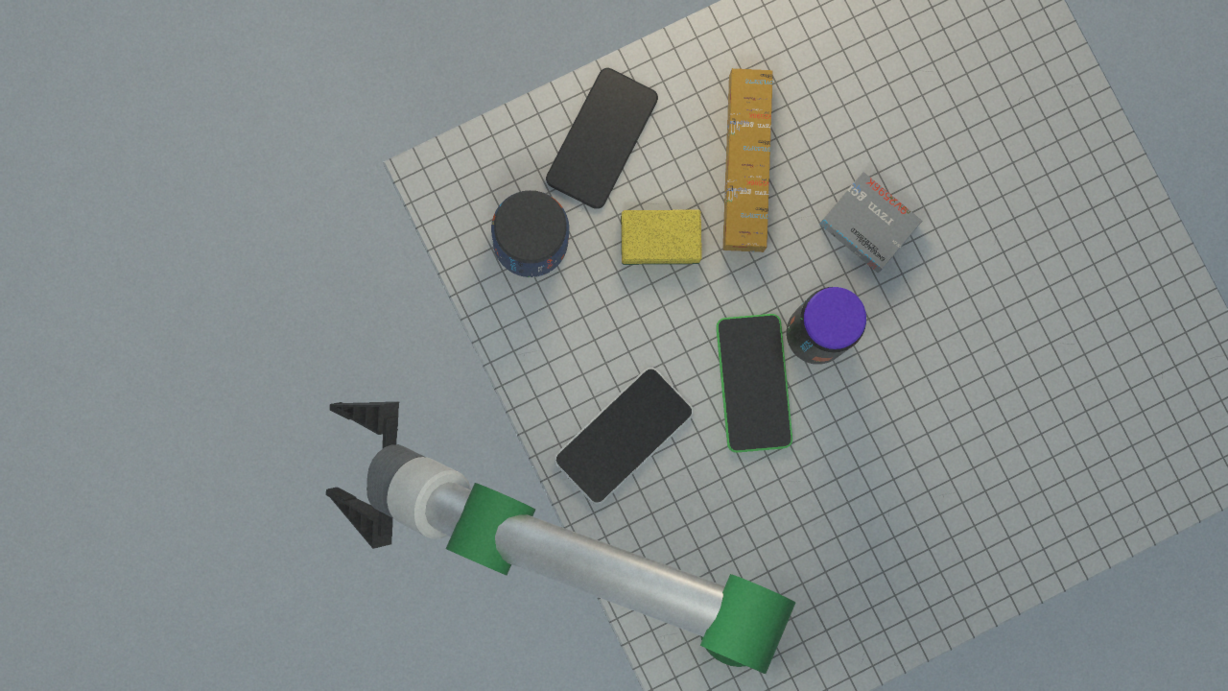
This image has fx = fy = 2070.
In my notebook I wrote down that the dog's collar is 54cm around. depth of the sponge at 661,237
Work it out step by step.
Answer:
True size ≈ 6.0 cm
Endpoints: (661, 210), (661, 264)
Size in pixels = 264 − 210 = 54 px
Depth = focal length × true size ÷ size in pixels = 2070 × 6.0 ÷ 54 = 230.0 cm
